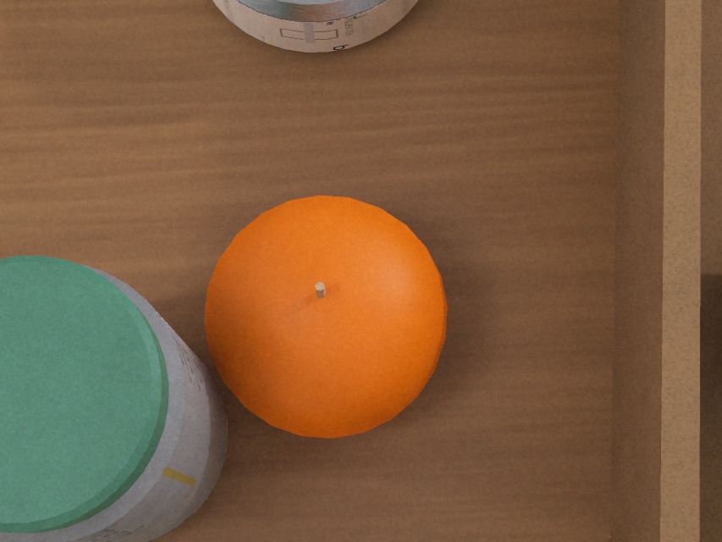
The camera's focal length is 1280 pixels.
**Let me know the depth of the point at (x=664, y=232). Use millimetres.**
353

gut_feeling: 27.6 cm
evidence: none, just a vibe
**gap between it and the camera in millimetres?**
353

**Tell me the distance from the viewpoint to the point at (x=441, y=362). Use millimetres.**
421

